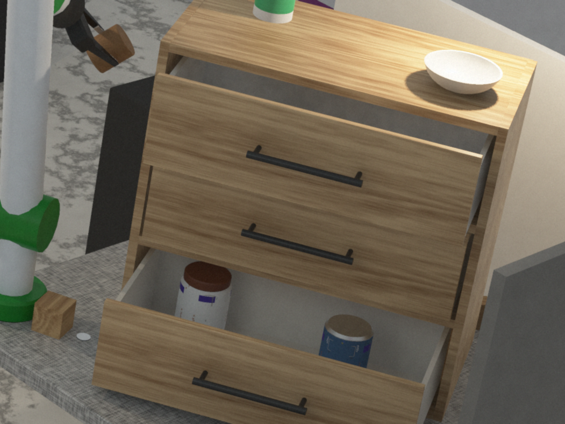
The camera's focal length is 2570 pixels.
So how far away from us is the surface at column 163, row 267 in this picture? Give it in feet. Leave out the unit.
13
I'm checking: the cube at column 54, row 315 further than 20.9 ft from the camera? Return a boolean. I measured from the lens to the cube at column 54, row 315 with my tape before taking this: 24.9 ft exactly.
True
